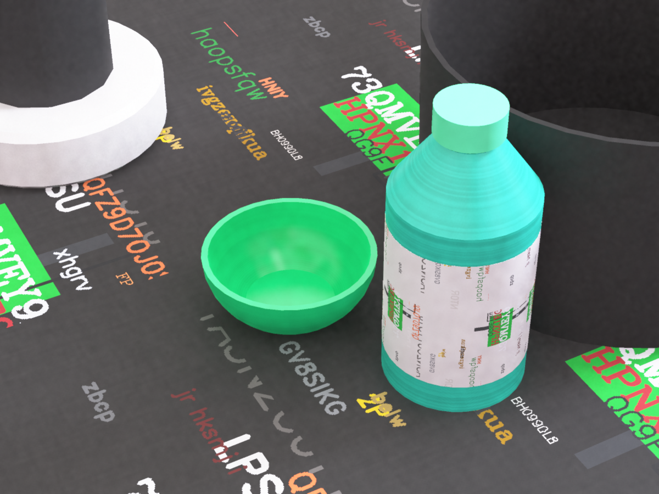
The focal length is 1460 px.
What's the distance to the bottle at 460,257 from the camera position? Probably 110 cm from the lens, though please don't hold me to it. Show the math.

Real size ≈ 6.4 cm
Endpoints: (384, 239), (537, 255)
Apparent size = √((537 - 384)² + (255 - 239)²) = 154 px
Distance = focal length × real size / apparent size = 1460 × 6.4 / 154 = 60.7 cm
